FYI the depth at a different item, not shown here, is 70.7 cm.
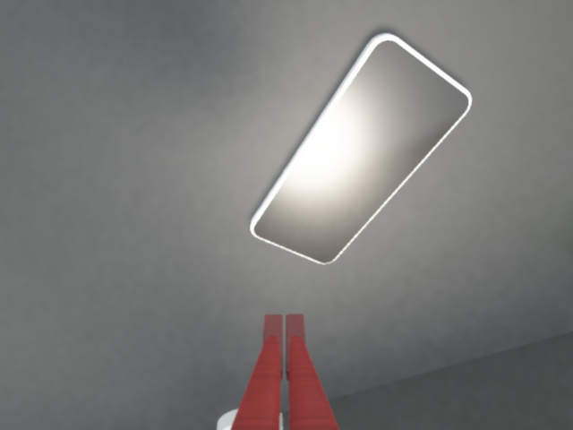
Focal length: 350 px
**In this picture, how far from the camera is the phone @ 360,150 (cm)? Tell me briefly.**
It's roughly 22.3 cm from the lens.

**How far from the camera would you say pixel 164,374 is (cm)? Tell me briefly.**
I'd estimate 37.5 cm.

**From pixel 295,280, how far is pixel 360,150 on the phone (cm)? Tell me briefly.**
It's about 13.3 cm.

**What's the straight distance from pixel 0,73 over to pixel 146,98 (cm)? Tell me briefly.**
That's roughly 7.7 cm.

